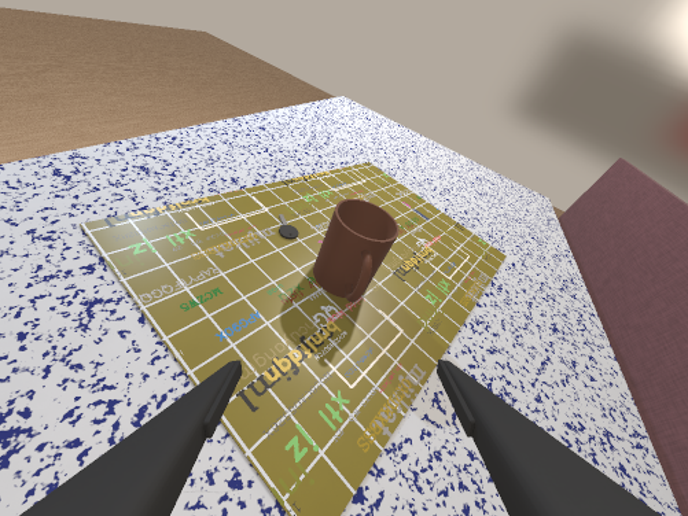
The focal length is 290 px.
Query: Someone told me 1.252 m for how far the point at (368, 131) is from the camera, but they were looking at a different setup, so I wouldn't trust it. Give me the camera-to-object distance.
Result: 0.9 m
